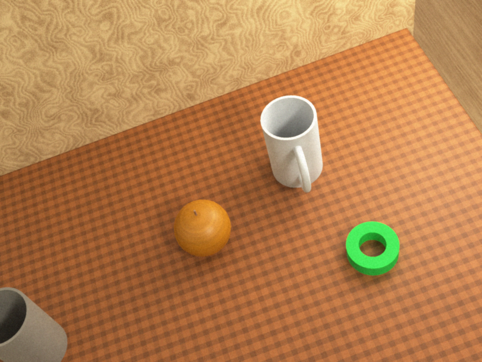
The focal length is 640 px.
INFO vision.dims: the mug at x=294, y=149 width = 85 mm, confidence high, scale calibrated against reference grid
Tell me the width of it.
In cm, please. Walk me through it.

Real size = 8.5 cm (as stated)
There's nothing to calculate: the width is 8.5 cm.
